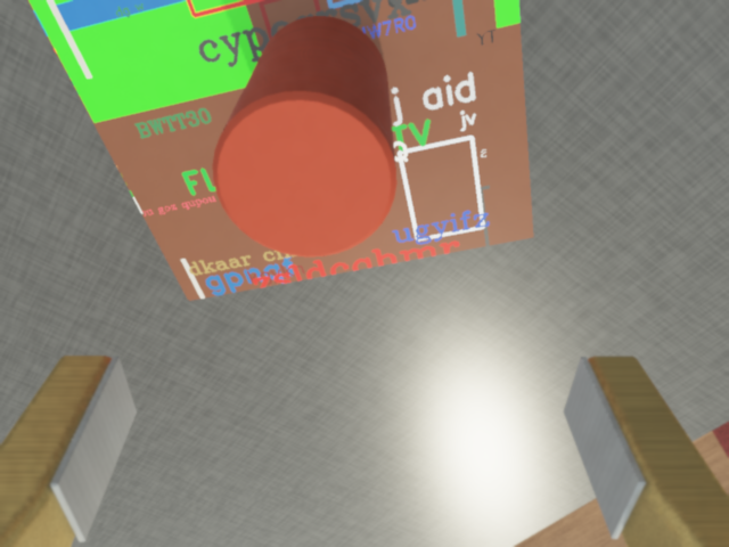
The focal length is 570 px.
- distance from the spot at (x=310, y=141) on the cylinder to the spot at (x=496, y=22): 9 centimeters.
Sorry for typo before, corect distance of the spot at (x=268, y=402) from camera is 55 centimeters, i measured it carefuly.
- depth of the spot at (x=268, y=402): 55 centimeters.
